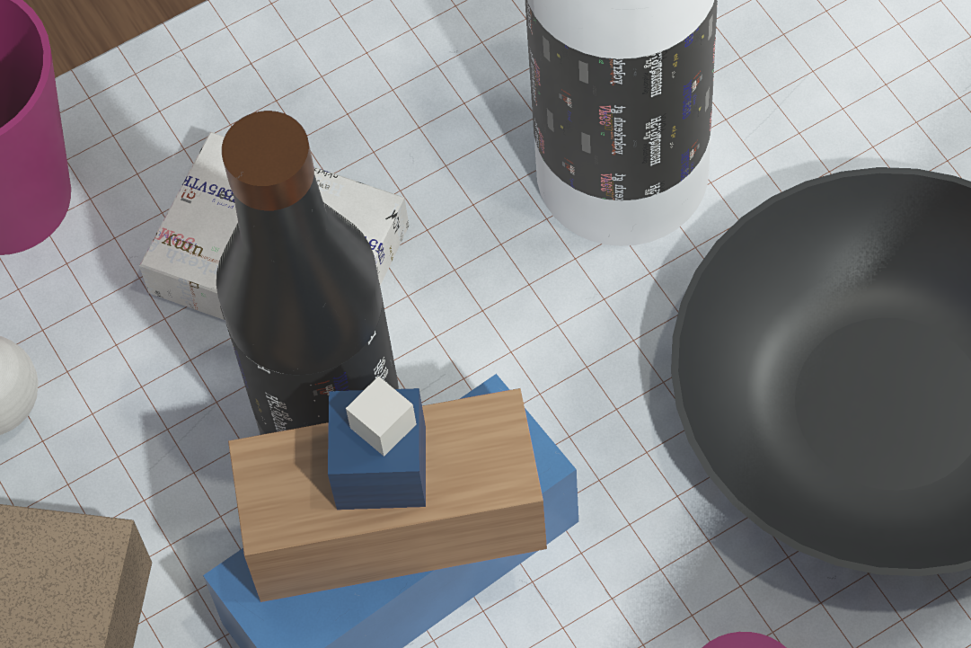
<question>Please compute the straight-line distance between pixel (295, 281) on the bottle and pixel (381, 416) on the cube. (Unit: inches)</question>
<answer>2.3 inches.</answer>
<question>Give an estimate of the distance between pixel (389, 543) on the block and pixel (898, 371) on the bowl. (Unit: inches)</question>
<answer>9.7 inches.</answer>
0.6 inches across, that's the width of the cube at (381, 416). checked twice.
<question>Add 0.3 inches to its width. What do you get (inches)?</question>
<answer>0.9 inches.</answer>
